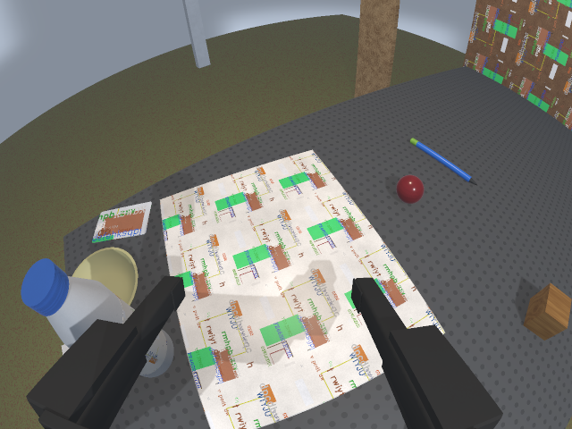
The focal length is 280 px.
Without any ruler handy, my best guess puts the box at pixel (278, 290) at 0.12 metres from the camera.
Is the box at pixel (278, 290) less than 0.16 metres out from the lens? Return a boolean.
false
